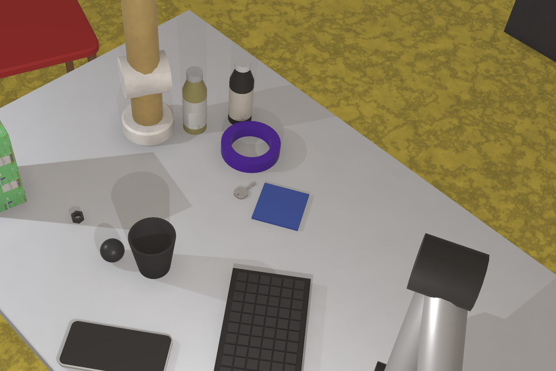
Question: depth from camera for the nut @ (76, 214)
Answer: It's 1303 millimeters away.

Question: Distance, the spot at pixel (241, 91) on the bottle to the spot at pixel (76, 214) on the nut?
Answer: Looks like 373 millimeters.

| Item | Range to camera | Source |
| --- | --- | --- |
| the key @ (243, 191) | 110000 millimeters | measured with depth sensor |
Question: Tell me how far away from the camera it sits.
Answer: That 110000 millimeters doesn't fit this picture. I'd estimate 1367 millimeters.

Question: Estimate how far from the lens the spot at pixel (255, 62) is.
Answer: Depth: 1601 millimeters.

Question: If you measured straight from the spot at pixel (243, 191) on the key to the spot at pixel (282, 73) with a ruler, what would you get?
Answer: Roughly 1597 millimeters in a straight line.

